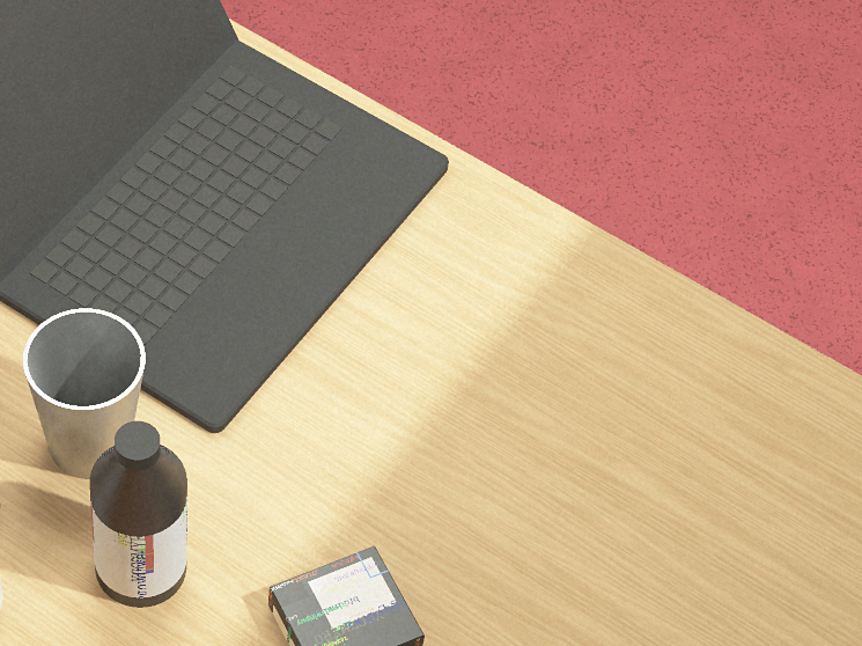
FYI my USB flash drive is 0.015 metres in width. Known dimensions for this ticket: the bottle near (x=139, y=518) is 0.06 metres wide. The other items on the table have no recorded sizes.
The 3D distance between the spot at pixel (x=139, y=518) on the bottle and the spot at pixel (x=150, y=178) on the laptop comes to 0.37 metres.
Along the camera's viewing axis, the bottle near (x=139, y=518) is 1.38 metres out.
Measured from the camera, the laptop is 1.66 metres away.
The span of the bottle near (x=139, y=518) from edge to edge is 0.06 metres.
